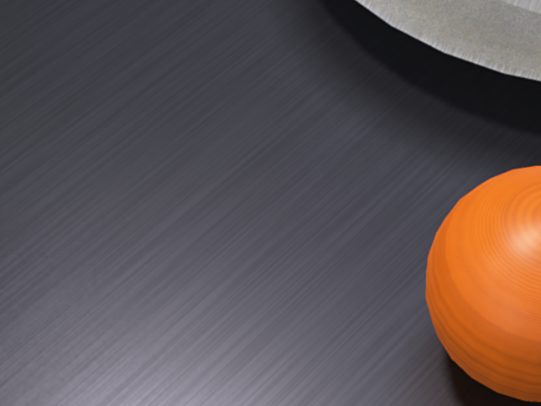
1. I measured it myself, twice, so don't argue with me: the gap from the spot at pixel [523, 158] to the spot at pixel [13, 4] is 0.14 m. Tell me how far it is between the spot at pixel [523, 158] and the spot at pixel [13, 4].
0.14 m.
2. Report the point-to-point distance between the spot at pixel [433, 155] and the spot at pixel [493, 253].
Approx. 0.07 m.
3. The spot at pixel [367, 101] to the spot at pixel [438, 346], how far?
Approx. 0.072 m.
